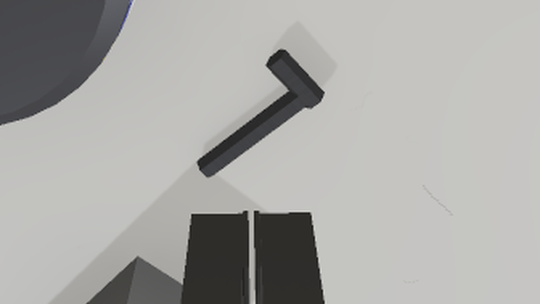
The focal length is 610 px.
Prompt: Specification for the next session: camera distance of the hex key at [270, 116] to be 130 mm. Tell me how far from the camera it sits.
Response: Seen from the camera, the hex key at [270, 116] lies at a depth of 167 mm.

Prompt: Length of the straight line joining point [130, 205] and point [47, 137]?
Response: The straight-line distance between point [130, 205] and point [47, 137] is 33 mm.

